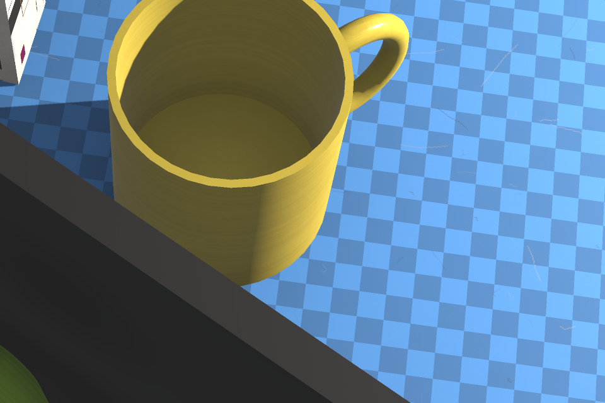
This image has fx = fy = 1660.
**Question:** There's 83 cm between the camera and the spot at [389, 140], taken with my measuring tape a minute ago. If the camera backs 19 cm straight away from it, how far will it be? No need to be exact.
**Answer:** That would be 102 cm.

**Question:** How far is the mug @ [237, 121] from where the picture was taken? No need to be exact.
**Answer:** Depth: 82 cm.

